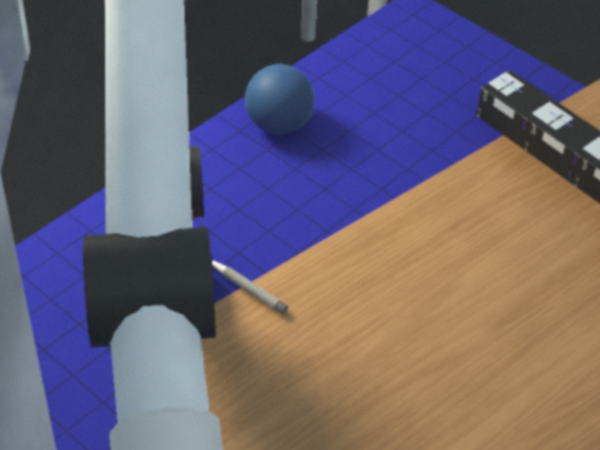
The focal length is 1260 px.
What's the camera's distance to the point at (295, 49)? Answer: approximately 248.9cm
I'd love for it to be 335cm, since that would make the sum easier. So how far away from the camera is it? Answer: approximately 248.9cm
